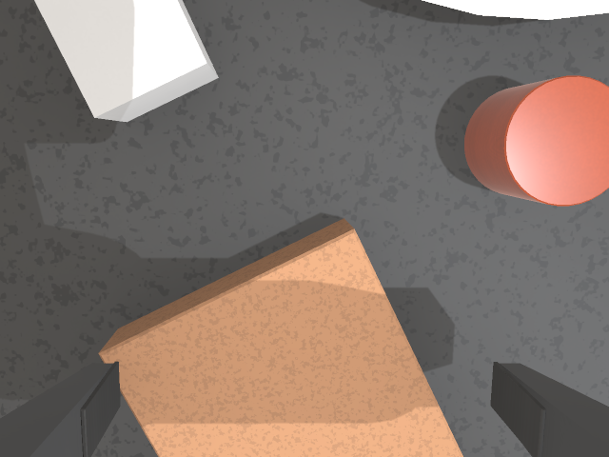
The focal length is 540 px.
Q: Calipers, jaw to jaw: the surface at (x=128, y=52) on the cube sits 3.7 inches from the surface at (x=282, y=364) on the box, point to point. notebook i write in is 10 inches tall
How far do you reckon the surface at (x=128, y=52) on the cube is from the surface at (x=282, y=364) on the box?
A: 3.7 inches
